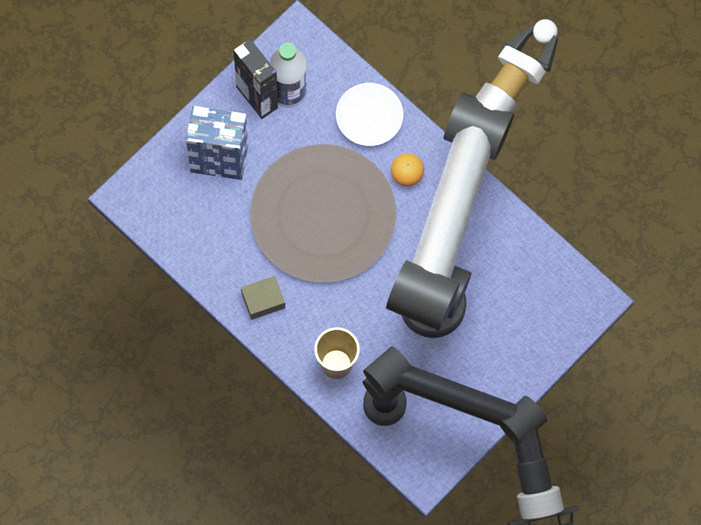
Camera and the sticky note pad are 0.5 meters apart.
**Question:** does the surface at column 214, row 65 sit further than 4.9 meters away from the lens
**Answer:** Yes.

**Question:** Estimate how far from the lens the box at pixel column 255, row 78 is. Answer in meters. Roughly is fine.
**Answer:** Around 4.6 meters.

